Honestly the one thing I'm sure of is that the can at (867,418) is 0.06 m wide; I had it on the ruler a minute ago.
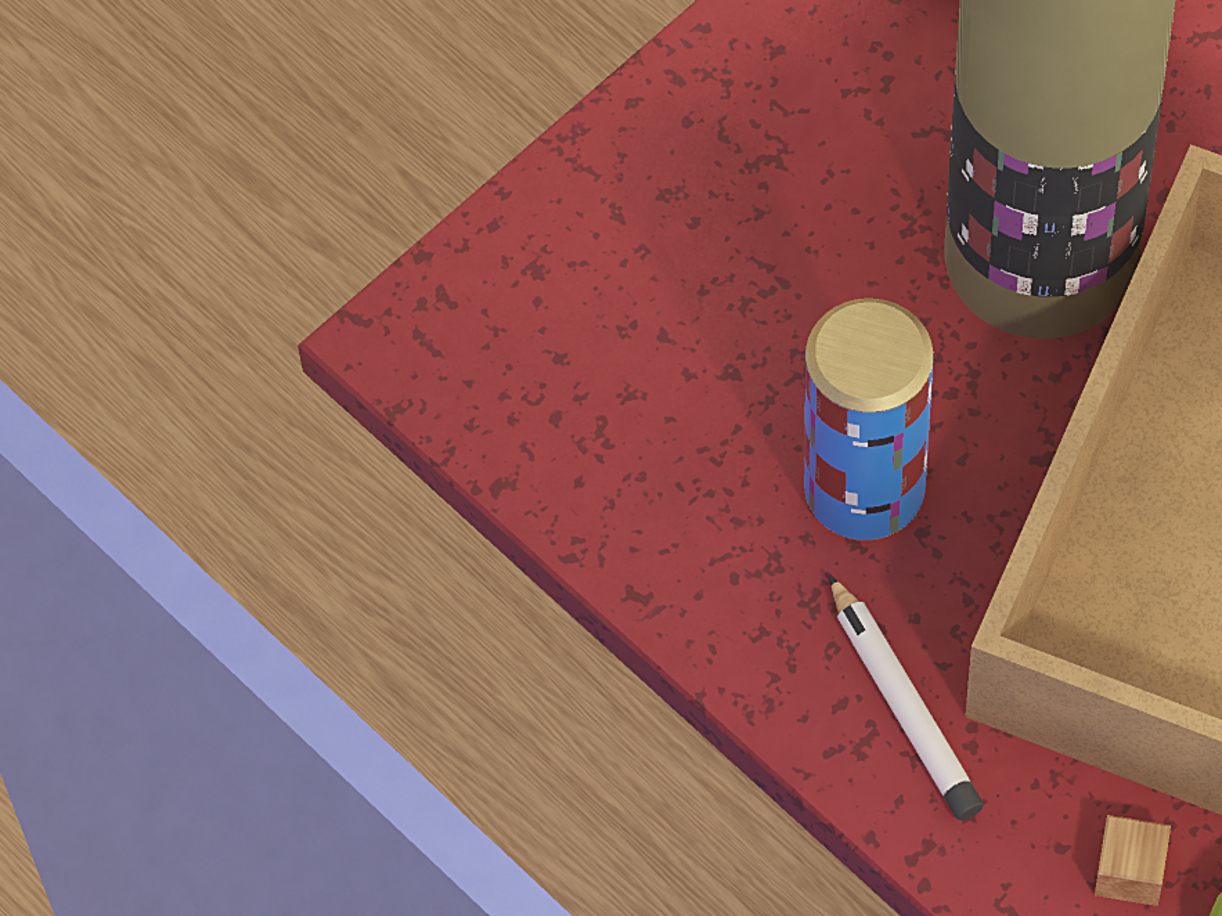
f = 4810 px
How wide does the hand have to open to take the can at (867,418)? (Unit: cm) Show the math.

True span ~ 6.0 cm (your figure)
There's nothing to calculate: the width is 6.0 cm.
